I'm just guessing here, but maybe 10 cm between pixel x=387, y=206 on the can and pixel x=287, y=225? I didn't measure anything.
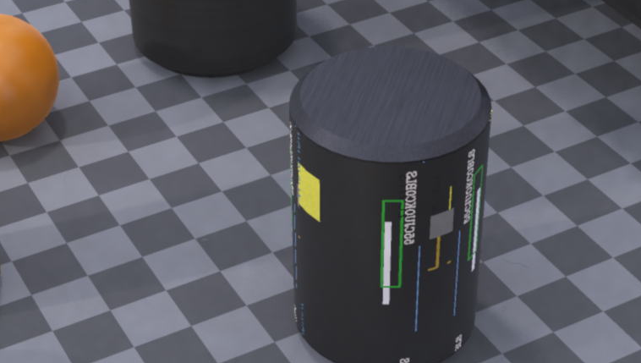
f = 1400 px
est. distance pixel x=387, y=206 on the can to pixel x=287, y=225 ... 13.6 cm
